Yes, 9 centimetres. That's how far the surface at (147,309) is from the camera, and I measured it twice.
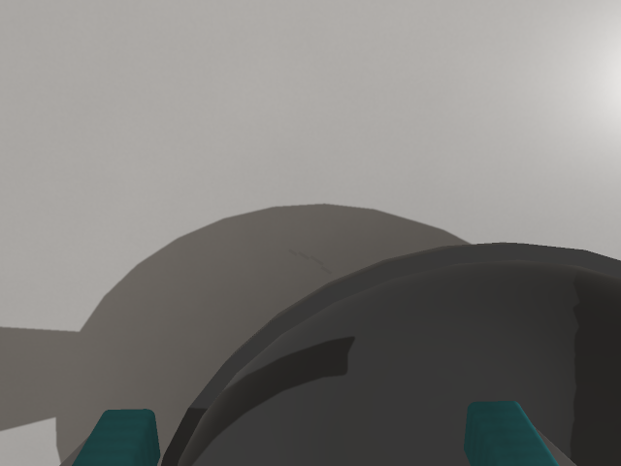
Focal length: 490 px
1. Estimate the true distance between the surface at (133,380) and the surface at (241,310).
It comes to 2.6 centimetres.
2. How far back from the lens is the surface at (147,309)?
The camera is 9 centimetres from the surface at (147,309).
